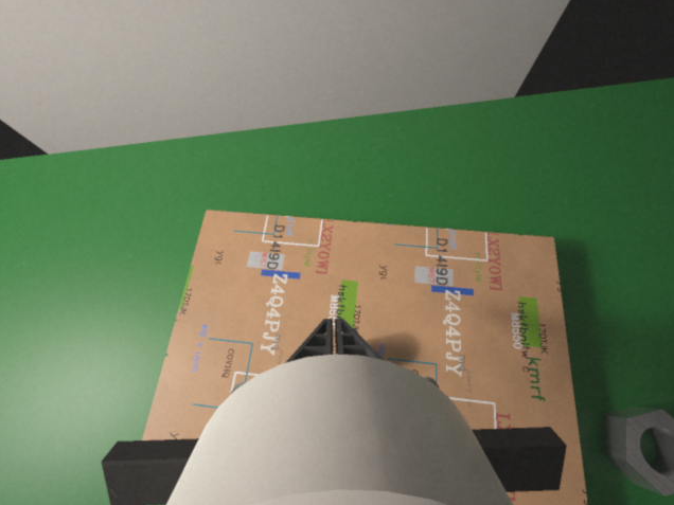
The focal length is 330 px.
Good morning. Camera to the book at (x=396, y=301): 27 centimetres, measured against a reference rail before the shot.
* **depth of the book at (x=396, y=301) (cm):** 27
